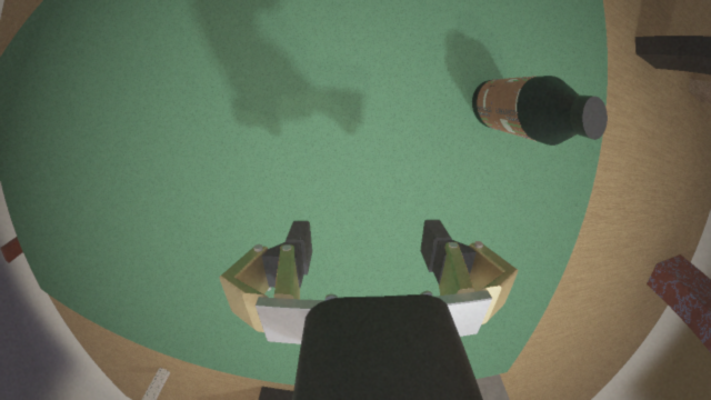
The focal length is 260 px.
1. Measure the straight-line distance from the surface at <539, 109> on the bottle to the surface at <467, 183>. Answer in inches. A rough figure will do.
6 inches
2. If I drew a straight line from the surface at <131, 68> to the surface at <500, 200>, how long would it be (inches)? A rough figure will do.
22 inches
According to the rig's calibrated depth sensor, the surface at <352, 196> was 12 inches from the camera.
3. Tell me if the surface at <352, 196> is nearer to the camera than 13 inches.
yes
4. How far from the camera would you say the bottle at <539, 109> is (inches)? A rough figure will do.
6 inches
